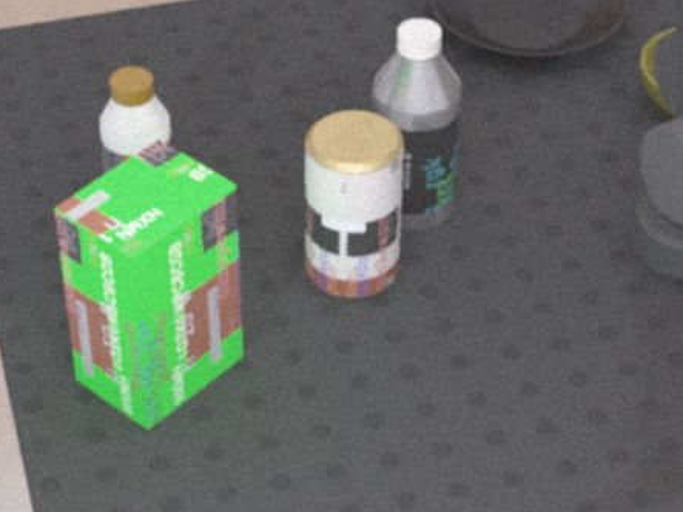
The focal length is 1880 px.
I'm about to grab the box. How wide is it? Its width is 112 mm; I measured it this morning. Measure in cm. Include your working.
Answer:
Real size: about 11.2 cm, as given
Answer: 11.2 cm
